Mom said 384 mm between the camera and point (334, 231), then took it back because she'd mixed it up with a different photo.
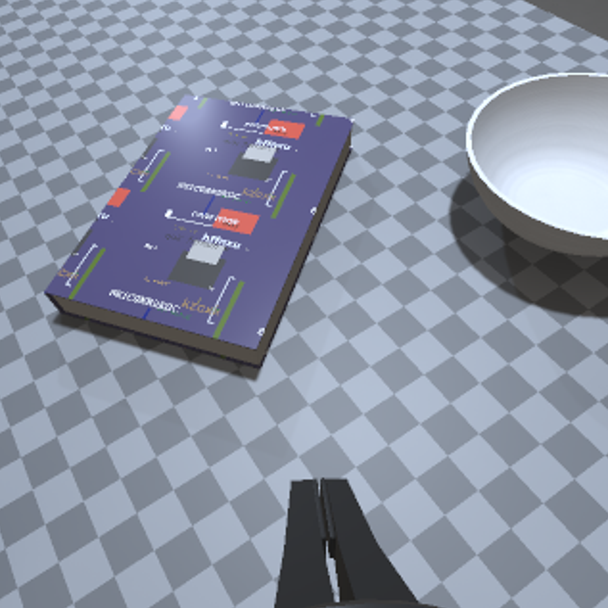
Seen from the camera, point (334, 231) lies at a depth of 325 mm.
